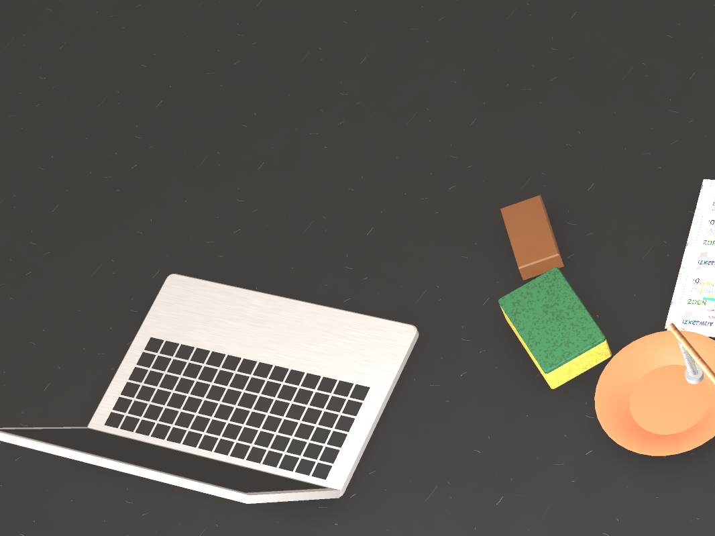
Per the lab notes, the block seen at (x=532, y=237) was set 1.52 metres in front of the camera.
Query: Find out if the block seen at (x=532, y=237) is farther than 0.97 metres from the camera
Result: Yep.
